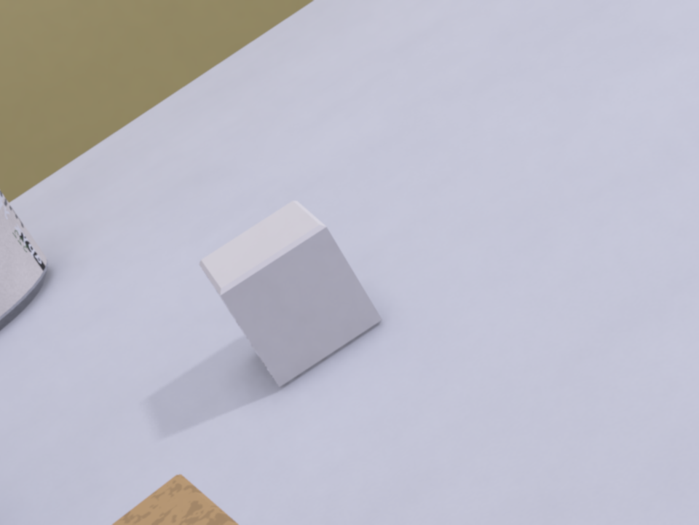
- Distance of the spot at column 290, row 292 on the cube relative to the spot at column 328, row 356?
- Around 1.8 cm.
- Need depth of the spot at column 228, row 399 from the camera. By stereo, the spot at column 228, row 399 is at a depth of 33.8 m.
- About 33.8 cm, going by the photo. Is 33.8 m a typo?
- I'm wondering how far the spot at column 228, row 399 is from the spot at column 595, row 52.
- Around 15.6 cm.
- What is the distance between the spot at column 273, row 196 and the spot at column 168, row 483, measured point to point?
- Around 23.5 cm.
